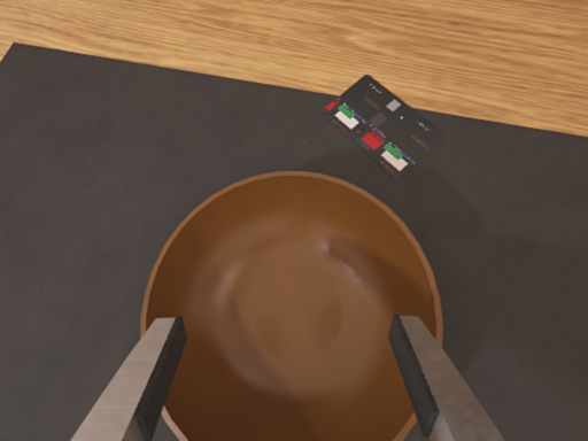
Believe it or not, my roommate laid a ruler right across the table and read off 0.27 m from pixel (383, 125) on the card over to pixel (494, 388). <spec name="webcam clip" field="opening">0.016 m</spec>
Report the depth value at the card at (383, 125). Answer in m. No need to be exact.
0.34 m
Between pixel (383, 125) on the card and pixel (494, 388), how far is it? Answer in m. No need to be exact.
0.27 m
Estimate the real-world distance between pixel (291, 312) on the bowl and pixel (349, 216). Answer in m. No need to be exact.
0.11 m
